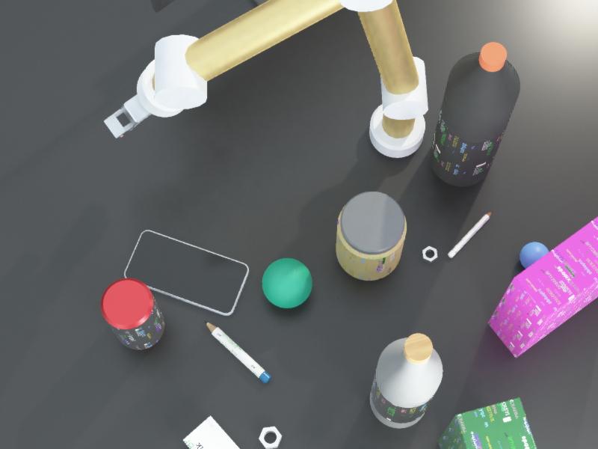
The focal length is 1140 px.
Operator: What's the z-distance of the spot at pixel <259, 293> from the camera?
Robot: 155 cm
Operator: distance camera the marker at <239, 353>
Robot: 151 cm
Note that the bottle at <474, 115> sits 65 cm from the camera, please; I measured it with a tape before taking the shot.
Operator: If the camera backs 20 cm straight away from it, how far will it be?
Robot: 85 cm
